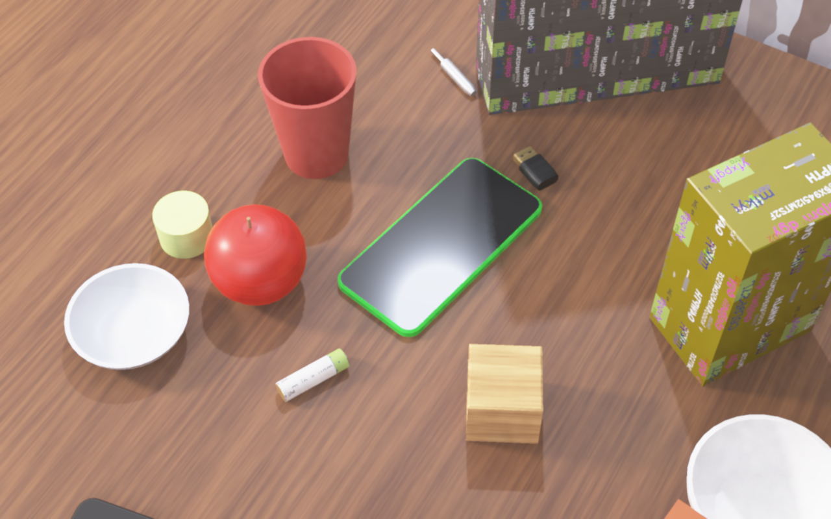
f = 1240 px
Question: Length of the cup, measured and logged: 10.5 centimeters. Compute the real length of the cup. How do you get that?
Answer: Physical span: about 10.5 cm, as given
No estimate is needed, so the answer is 10.5 cm.
